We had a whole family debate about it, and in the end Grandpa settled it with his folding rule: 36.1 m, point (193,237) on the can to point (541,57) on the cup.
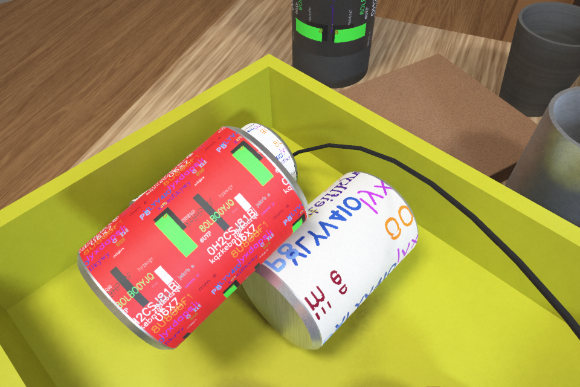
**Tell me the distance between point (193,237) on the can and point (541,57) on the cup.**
It looks closer to 36.1 centimeters, so I'd double-check that 36.1 m.

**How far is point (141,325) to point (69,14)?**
Approximately 258.8 centimeters.

